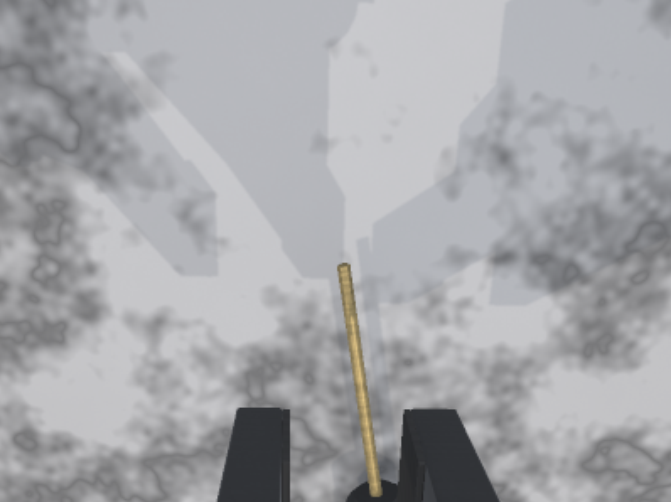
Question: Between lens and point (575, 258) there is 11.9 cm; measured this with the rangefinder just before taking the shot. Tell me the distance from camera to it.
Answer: 11.9 cm, going by the figure you gave.

